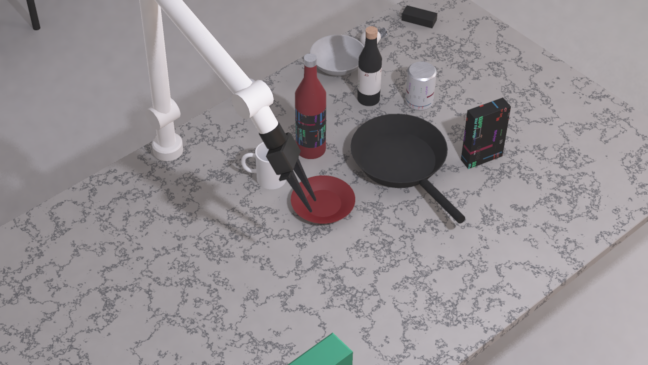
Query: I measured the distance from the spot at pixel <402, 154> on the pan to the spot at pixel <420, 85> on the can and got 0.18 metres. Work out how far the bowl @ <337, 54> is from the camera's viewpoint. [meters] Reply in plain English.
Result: It's 2.95 meters away.
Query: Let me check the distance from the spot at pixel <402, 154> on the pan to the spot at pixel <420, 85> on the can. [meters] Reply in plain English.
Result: That's given as 0.18 meters.
